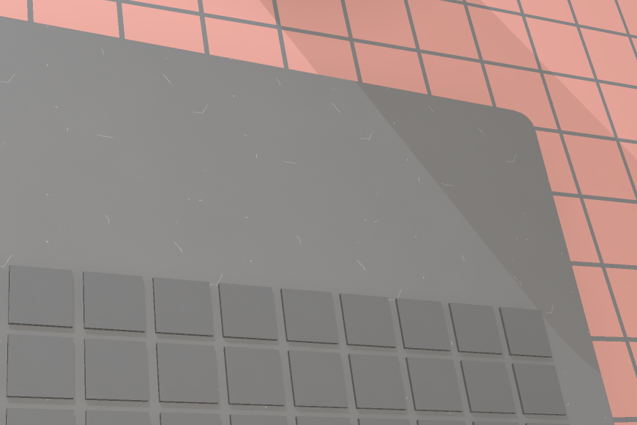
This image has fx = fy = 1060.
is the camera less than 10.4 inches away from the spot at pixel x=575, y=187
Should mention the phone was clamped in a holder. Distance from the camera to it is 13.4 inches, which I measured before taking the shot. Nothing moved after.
No

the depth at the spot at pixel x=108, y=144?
About 10.2 inches

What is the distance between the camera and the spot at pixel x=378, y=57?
About 13 inches

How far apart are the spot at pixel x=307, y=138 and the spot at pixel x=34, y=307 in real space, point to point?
About 3.6 inches

